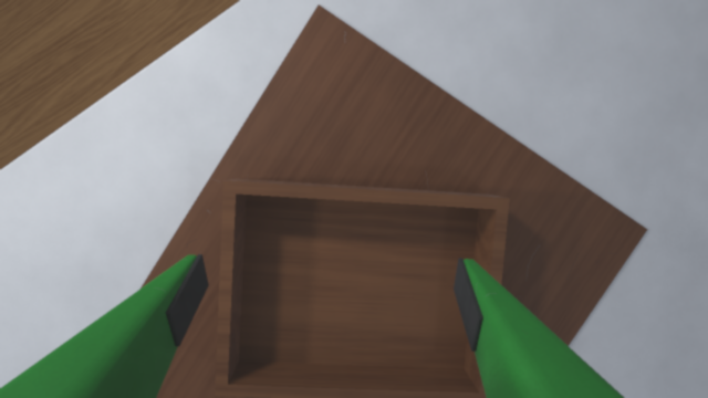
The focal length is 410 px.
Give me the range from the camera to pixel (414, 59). 298 millimetres
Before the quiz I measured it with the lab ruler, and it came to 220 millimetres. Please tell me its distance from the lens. 220 millimetres
